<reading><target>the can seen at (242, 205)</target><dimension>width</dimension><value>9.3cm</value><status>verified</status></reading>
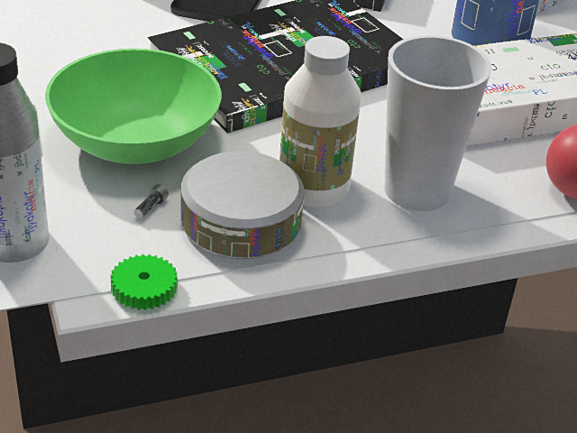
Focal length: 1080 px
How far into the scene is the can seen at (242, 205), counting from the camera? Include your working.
True size ~ 9.3 cm (from the question)
Edge pixels: (181, 204), (302, 204)
Apparent size = 302 - 181 = 121 px
Distance = focal length * true size / apparent size = 1080 * 9.3 / 121 = 83.0 cm
